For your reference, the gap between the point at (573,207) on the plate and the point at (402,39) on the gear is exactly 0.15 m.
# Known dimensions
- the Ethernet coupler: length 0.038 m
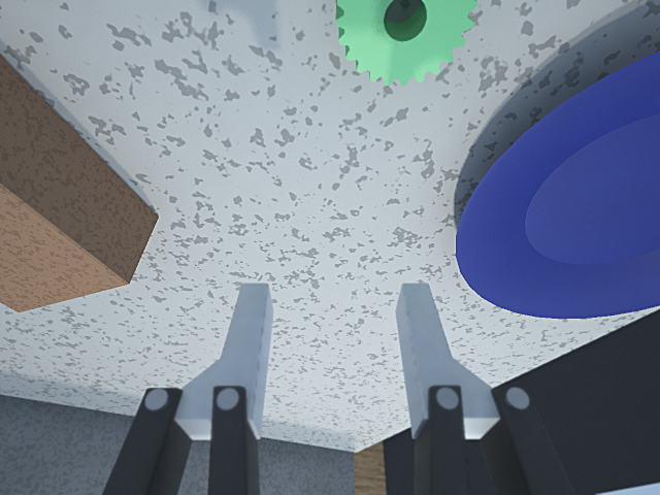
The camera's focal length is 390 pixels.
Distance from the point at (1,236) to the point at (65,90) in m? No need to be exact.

0.07

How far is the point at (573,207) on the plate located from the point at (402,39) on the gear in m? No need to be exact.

0.15

